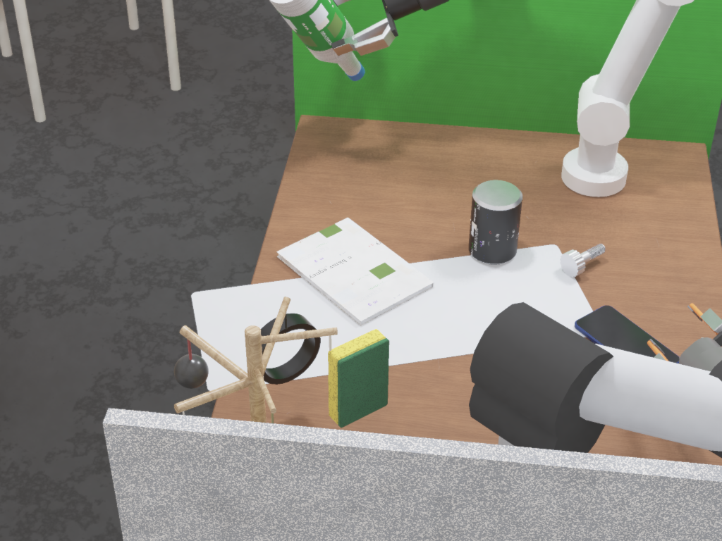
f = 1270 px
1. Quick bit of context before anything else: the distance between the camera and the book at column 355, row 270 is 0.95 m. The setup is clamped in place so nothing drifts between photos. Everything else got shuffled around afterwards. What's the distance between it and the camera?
0.95 m
